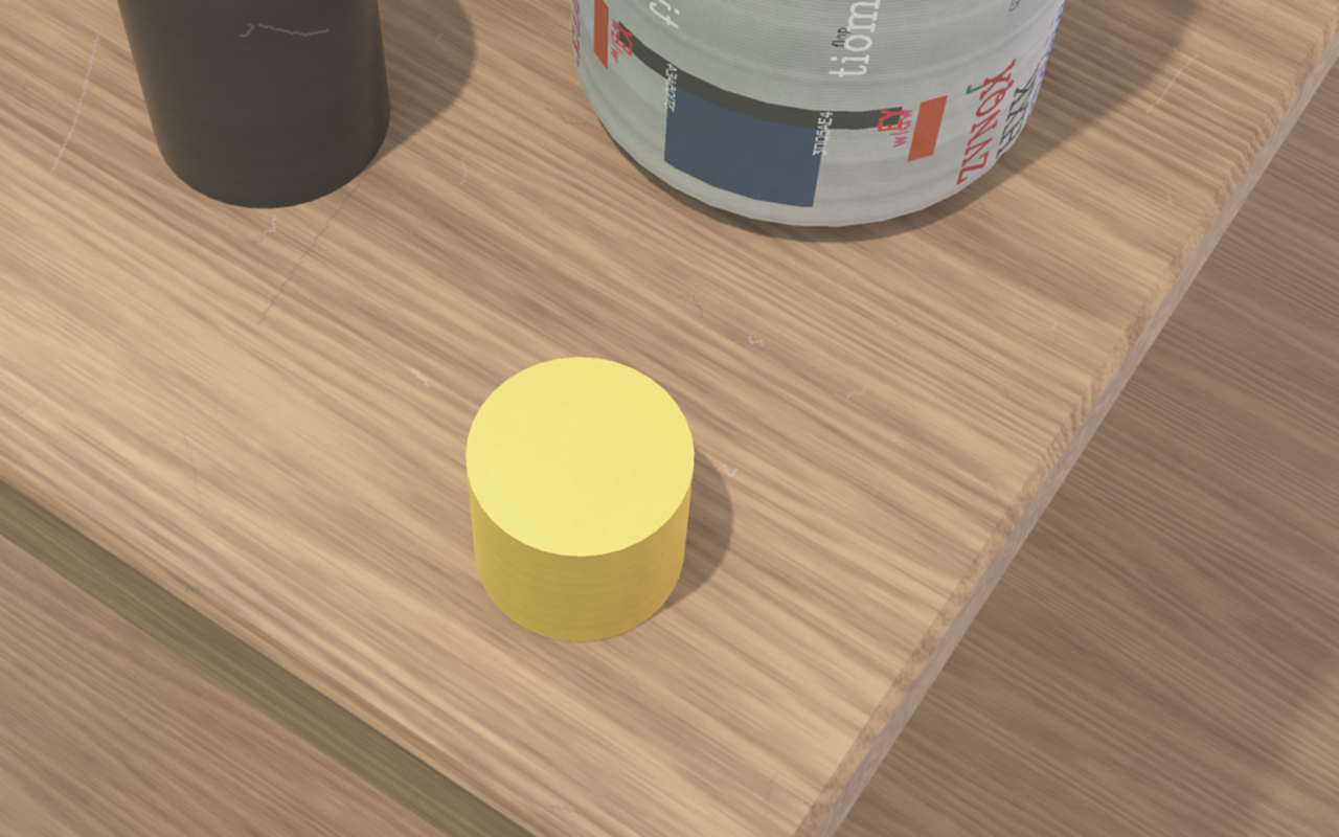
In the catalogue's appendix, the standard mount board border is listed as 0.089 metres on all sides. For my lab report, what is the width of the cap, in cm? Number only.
2.7

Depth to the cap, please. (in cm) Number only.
25.5

